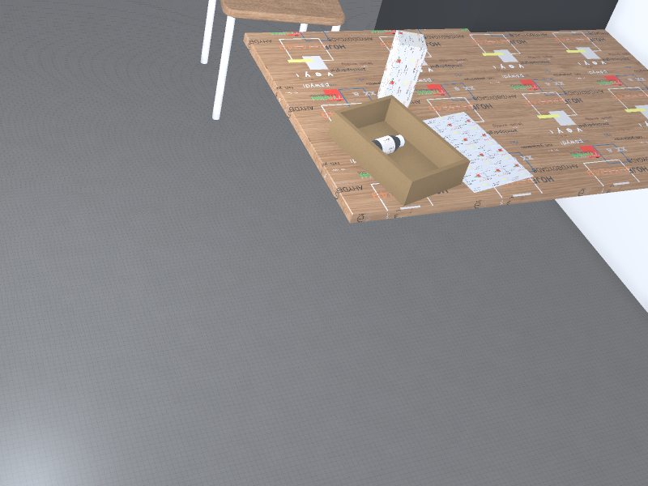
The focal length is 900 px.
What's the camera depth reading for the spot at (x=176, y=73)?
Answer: 11.6 ft
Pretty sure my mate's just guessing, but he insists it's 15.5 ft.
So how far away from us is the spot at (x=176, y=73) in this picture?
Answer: 11.6 ft
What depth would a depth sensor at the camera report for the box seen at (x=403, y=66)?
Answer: 7.7 ft
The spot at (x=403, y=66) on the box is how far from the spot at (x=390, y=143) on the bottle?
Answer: 0.8 ft
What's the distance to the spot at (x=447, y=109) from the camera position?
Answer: 8.2 ft
